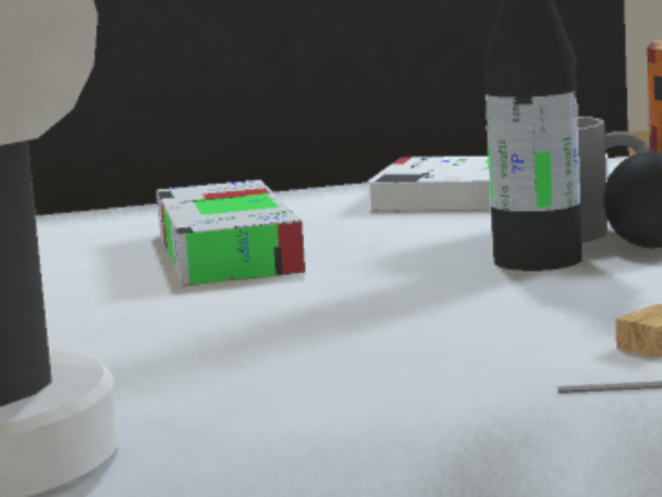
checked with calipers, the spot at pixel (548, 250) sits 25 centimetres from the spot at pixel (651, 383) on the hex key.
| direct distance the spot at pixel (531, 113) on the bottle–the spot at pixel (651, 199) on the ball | 10.4 centimetres |
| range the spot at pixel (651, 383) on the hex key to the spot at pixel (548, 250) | 25 centimetres |
